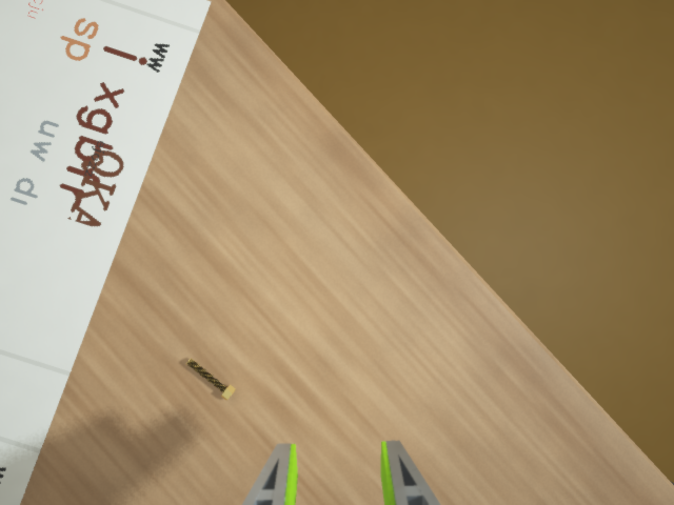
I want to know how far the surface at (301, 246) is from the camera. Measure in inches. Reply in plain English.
The z-distance from the camera to the surface at (301, 246) is 6.4 inches.
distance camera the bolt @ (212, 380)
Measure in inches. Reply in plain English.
In camera coordinates, the bolt @ (212, 380) has a depth of 6 inches.
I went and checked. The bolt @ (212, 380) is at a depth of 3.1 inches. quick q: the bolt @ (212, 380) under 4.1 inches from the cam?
yes
